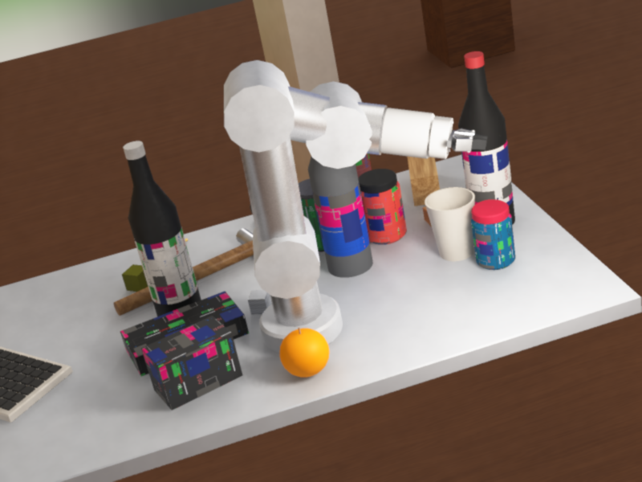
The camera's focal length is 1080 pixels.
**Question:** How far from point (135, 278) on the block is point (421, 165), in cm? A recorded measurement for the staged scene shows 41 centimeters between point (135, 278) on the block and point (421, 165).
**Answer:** 41 centimeters, going by the figure you gave.

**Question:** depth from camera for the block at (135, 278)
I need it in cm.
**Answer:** 136 centimeters.

